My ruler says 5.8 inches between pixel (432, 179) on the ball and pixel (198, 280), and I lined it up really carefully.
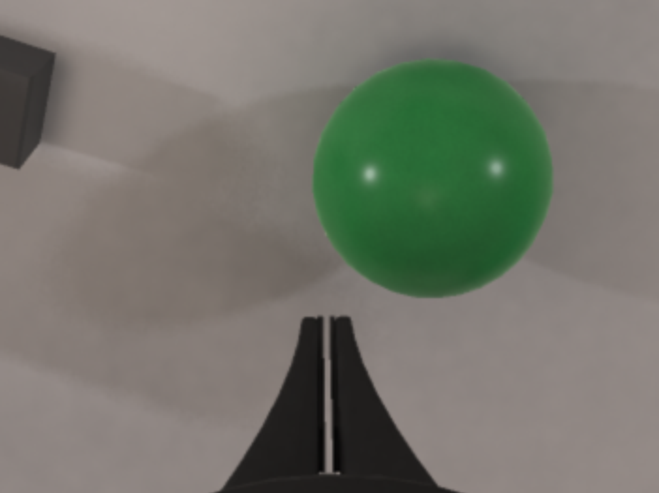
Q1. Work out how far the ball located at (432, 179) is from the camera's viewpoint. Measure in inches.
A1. 9.1

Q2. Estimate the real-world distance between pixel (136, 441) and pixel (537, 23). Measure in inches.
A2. 10.9

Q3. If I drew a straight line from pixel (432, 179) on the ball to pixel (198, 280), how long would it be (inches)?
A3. 5.8

